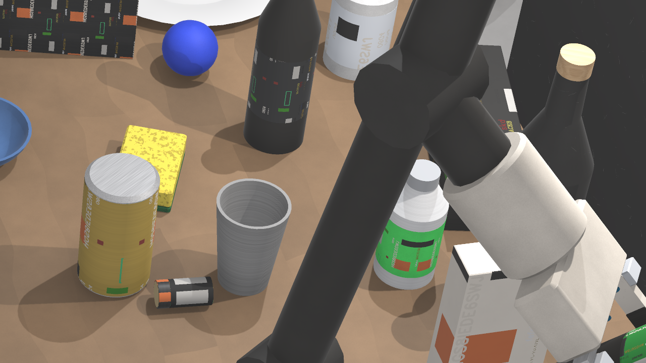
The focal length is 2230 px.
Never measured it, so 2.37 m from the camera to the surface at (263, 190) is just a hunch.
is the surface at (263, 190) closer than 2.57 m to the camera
yes
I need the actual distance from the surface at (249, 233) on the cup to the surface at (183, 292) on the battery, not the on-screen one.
0.08 m
